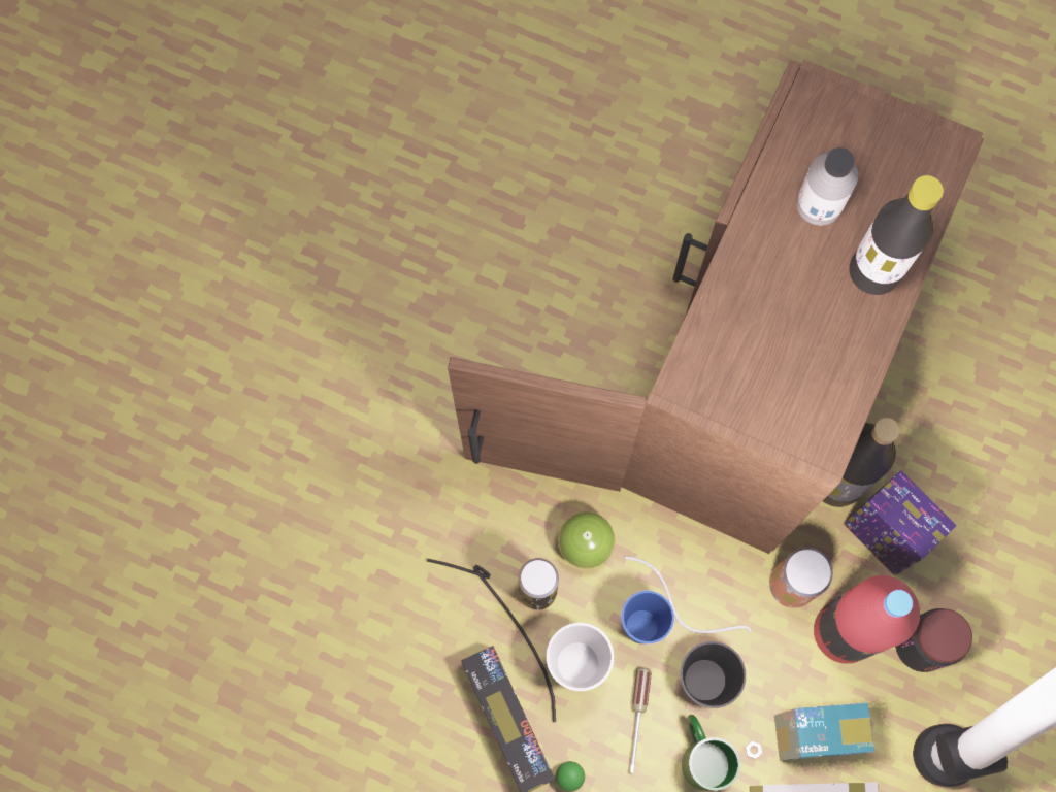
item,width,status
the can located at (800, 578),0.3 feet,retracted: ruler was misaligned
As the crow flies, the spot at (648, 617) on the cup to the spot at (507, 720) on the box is 0.8 feet.
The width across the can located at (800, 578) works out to 0.2 feet.
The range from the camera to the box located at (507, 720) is 6.5 feet.
